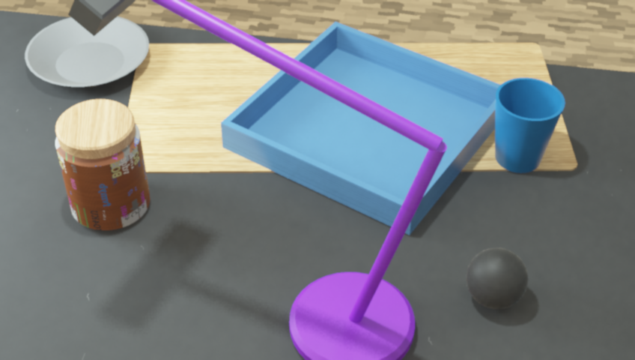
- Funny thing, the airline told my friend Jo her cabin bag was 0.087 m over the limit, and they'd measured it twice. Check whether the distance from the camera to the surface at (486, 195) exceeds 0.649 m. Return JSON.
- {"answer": true}
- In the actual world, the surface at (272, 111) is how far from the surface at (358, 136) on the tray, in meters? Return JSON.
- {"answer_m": 0.106}
